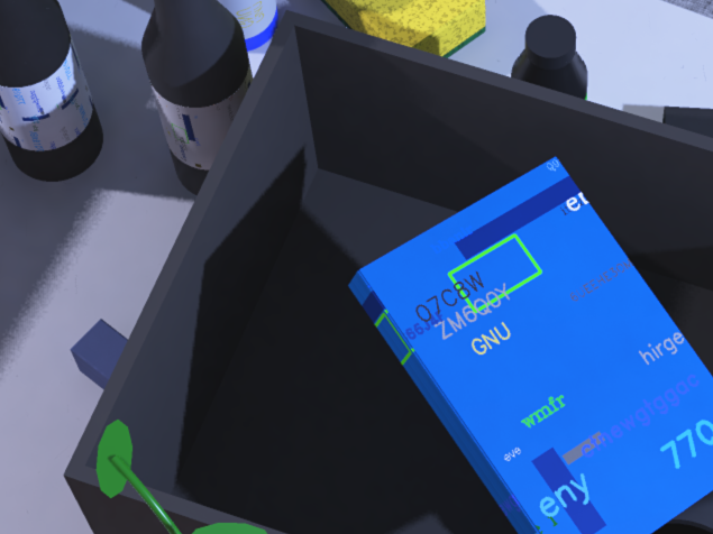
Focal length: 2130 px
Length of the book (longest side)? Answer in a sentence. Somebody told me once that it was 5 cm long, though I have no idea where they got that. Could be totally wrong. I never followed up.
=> Along its longest axis, the book measures 19.7 cm.
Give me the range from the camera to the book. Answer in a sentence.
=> The distance from the camera to the book is 112.1 cm.
